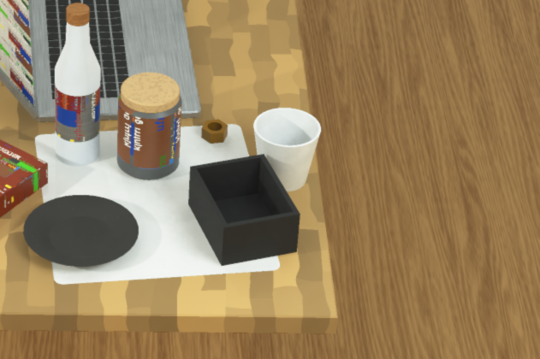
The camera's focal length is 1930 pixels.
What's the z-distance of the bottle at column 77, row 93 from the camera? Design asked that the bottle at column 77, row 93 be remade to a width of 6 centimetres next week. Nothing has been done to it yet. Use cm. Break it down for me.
True size ≈ 5.8 cm
Edges: (55, 84), (99, 84)
Size in the image = 99 − 55 = 44 px
Depth = focal length × true size ÷ size in the image = 1930 × 5.8 ÷ 44 = 254.4 cm
